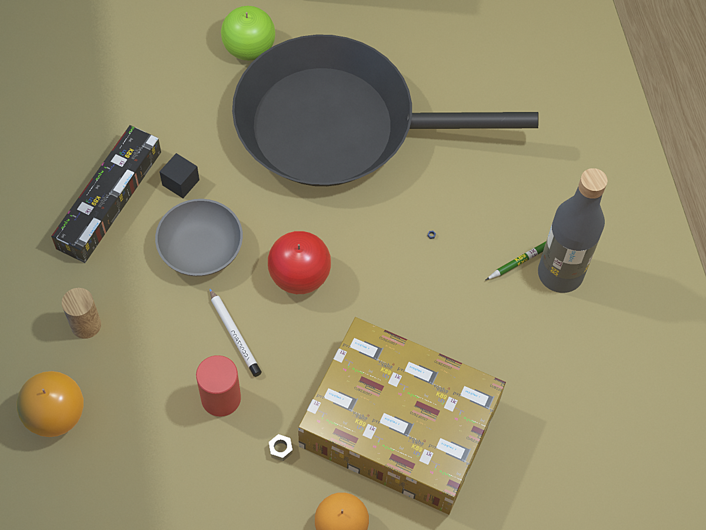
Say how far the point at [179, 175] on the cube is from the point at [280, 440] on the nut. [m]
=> 0.38 meters
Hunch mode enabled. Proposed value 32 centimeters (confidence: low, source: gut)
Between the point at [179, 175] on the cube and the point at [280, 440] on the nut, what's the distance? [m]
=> 0.38 meters
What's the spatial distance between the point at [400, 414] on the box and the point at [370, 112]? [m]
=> 0.47 meters
